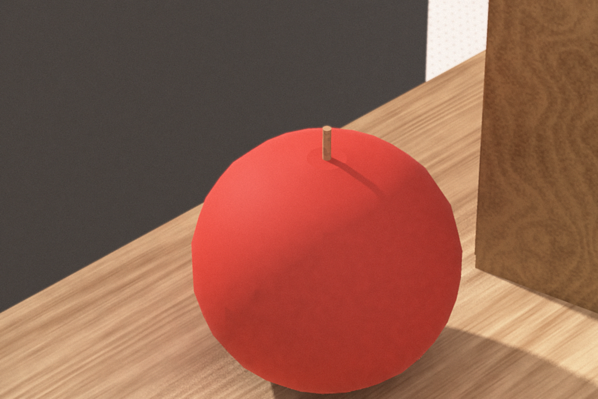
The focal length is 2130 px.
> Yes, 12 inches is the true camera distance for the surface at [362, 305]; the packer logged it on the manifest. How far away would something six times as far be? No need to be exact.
72 inches.
